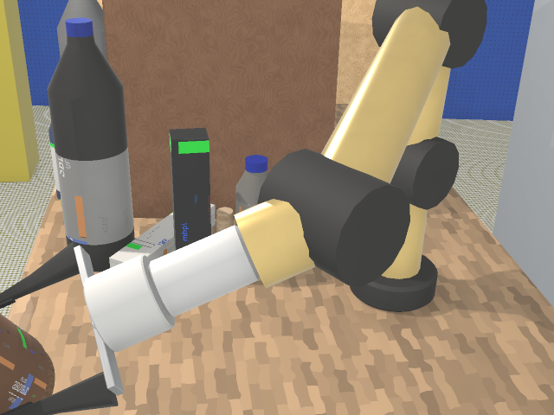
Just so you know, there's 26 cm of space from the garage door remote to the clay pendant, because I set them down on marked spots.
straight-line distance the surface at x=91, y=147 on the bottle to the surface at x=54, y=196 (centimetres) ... 30
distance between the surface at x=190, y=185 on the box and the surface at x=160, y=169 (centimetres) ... 18
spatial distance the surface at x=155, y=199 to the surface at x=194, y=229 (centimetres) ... 18
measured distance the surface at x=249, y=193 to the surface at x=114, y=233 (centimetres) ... 18
